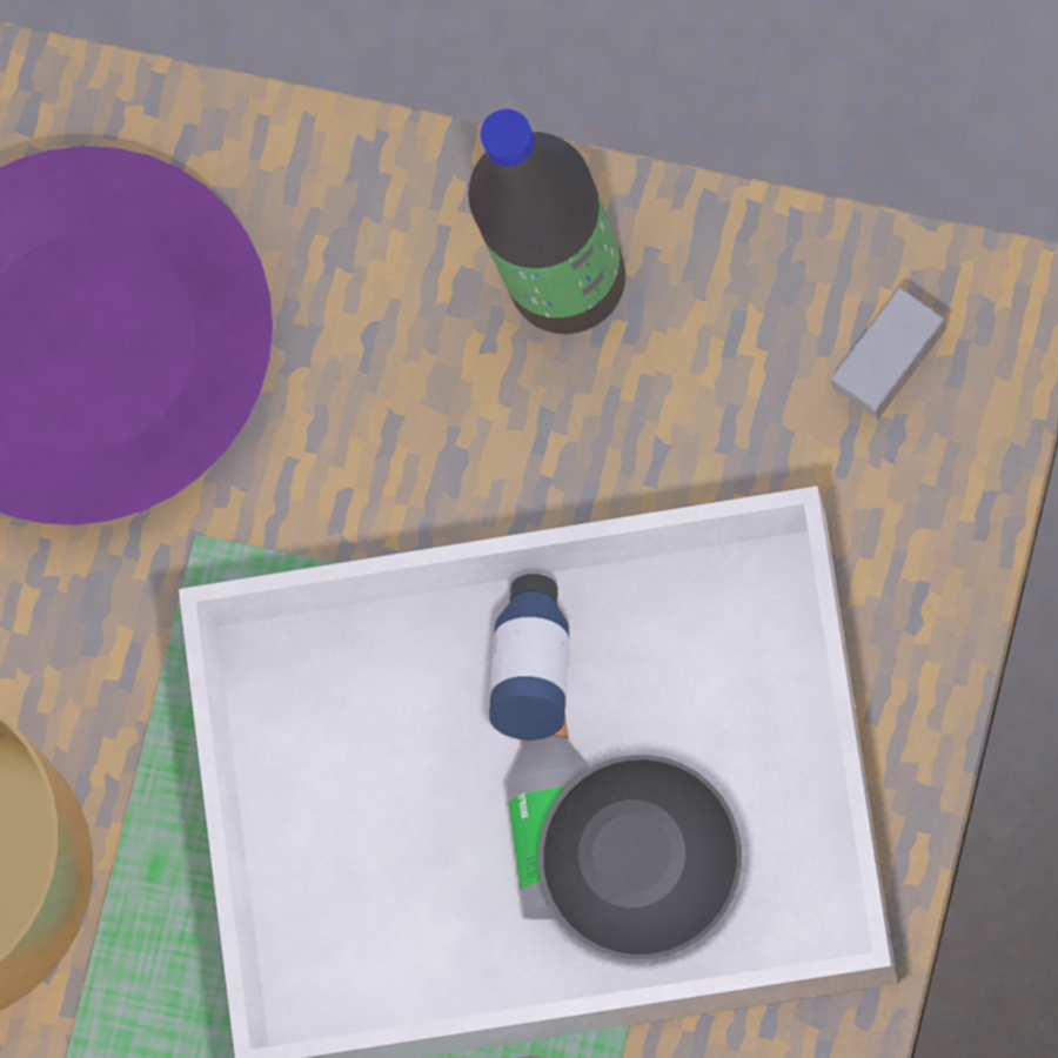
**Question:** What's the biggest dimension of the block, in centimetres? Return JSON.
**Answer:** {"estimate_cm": 8}

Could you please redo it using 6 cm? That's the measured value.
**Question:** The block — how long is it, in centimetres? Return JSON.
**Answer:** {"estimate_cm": 6}

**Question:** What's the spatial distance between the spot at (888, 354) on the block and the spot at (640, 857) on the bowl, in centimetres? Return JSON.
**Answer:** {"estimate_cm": 28}

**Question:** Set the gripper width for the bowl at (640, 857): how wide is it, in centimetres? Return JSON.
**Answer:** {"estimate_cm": 10}

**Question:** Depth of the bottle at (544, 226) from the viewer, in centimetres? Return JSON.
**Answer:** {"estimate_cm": 236}

